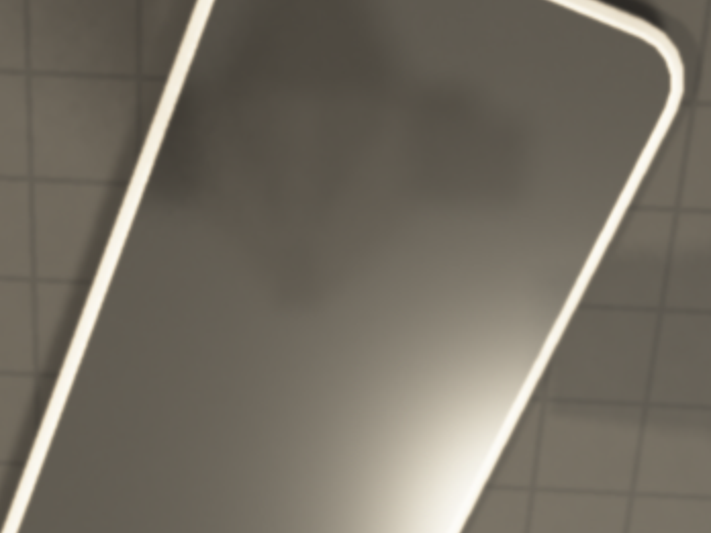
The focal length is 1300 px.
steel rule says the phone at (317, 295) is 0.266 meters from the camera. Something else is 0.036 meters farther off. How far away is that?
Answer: 0.302 meters.
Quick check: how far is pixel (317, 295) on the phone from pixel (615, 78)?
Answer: 0.072 meters.
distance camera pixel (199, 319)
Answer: 0.267 meters.
